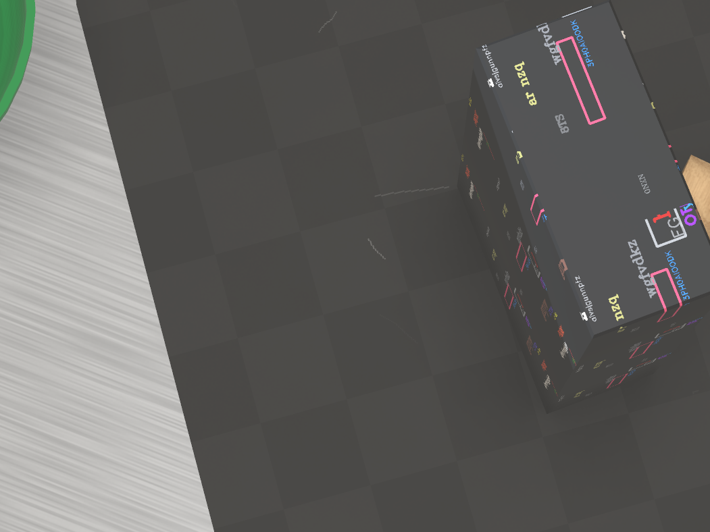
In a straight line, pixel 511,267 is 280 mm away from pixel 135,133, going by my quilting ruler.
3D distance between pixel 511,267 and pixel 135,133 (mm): 280
